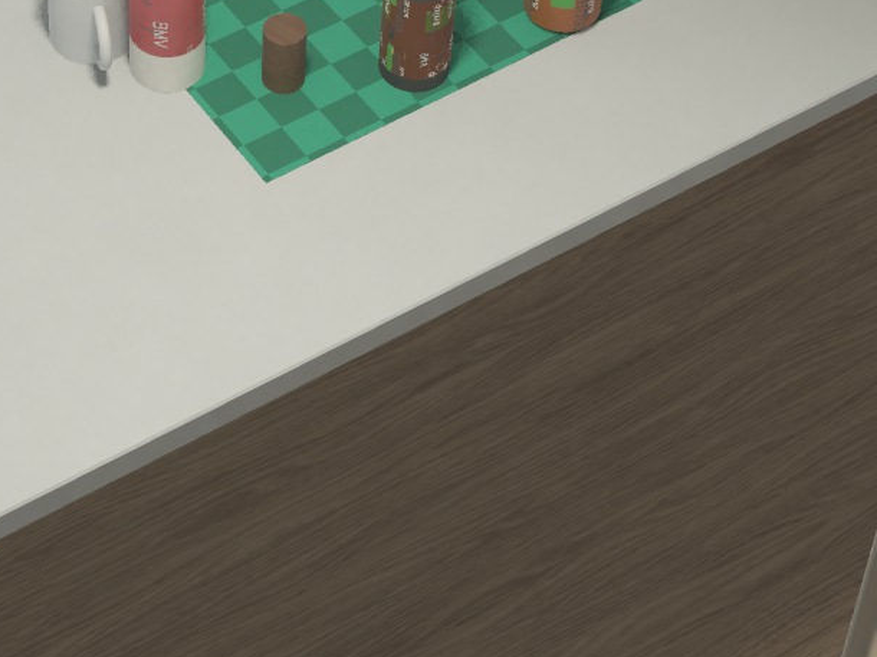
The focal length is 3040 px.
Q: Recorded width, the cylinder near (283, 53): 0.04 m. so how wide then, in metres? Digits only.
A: 0.04
